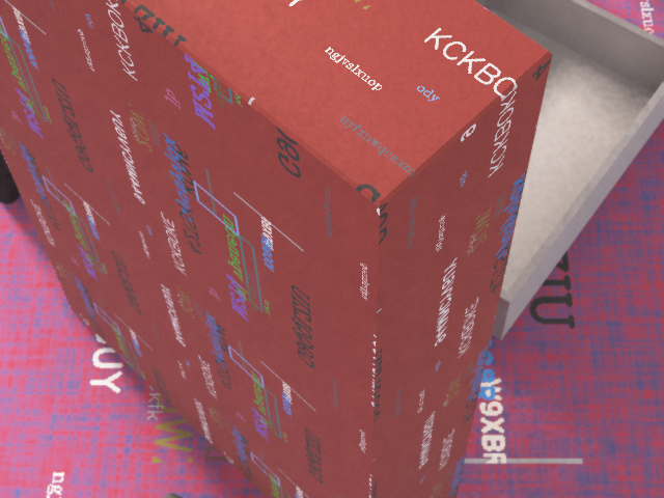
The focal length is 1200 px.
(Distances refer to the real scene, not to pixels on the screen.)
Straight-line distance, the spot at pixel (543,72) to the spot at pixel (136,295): 9 inches.
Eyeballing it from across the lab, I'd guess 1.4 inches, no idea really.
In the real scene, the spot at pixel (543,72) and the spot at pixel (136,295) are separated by 9 inches, point to point.
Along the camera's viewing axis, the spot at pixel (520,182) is 11.8 inches out.
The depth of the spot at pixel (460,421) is 16.6 inches.
